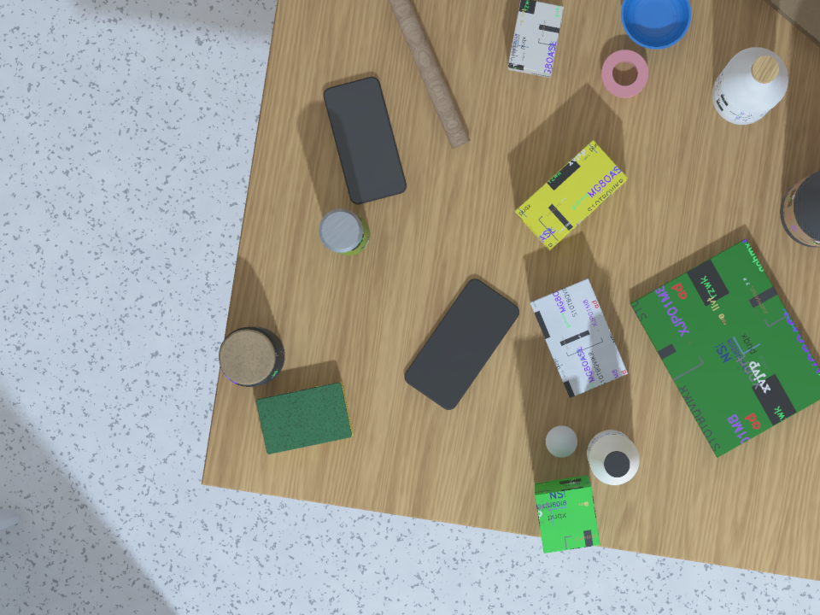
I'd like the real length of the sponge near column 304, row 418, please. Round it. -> That's around 0.1 m.
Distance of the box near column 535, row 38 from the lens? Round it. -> Its depth is about 2.9 m.
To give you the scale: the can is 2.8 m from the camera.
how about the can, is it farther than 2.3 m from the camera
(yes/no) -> yes
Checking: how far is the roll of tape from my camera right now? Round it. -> The camera is 2.9 m from the roll of tape.
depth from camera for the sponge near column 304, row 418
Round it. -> 2.9 m.
